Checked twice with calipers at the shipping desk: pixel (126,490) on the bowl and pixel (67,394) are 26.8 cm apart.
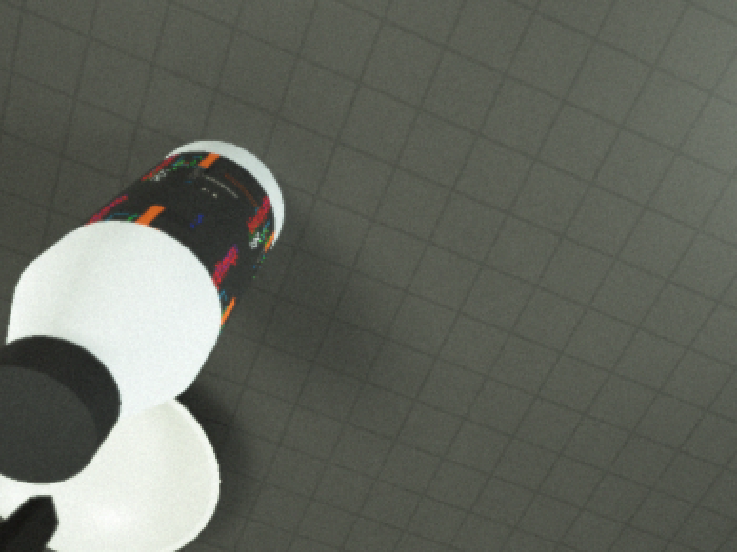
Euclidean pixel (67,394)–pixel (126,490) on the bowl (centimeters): 26.8
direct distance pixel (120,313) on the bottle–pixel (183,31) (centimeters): 16.2
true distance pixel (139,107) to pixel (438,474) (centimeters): 25
